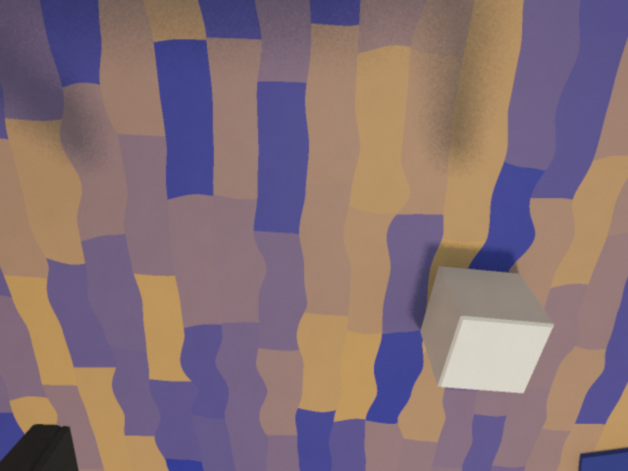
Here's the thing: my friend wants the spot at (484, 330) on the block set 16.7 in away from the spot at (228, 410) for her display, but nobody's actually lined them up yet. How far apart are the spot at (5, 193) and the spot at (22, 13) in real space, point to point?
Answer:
about 2.4 in
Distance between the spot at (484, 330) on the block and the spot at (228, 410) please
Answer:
about 4.9 in
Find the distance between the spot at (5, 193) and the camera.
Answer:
about 6.9 in
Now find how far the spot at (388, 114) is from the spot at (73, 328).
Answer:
about 5.9 in
